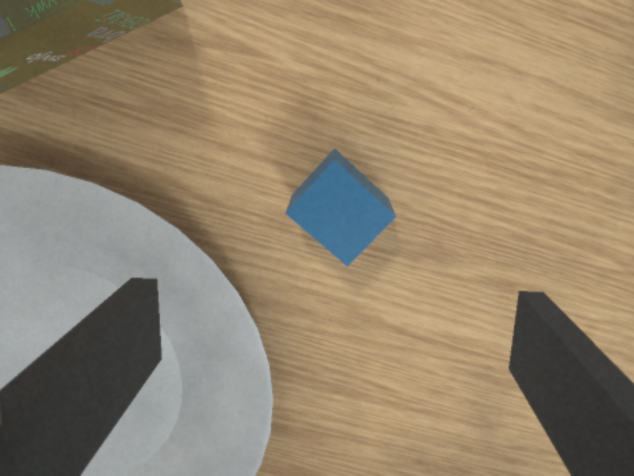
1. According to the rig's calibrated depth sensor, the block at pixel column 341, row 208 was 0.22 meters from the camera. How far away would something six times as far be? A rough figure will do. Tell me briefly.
It works out to 1.32 meters.
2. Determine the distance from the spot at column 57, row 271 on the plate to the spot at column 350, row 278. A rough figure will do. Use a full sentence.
From the spot at column 57, row 271 on the plate to the spot at column 350, row 278 it is 0.14 meters.
